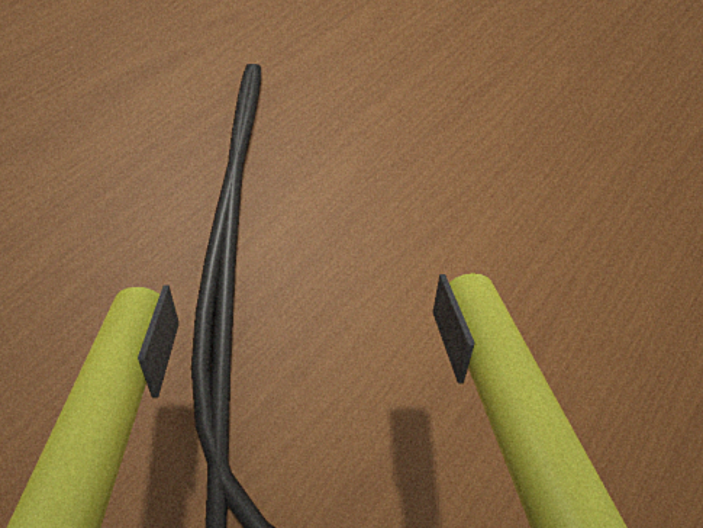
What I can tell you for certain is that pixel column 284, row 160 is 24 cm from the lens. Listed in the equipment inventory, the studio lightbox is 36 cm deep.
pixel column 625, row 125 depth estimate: 30 cm
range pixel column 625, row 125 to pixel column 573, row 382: 18 cm
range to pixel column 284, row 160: 24 cm
